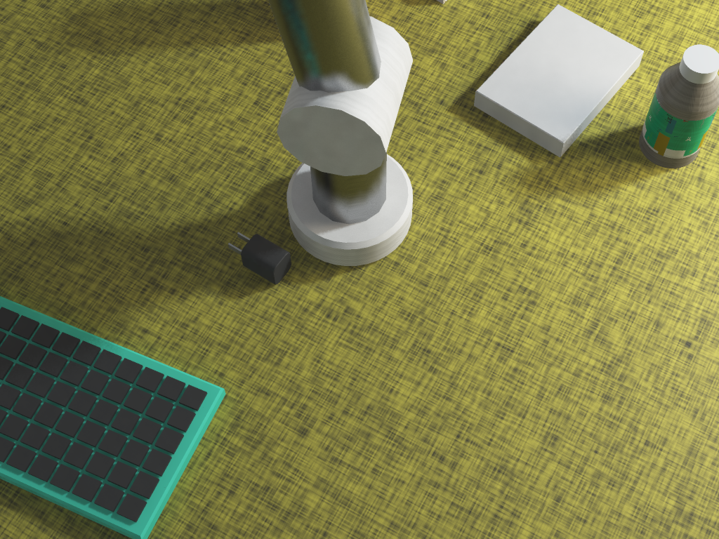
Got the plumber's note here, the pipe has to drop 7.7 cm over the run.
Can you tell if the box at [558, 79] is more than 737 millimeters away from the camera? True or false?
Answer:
True.
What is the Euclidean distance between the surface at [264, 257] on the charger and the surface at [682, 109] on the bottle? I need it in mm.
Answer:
Roughly 362 millimeters.
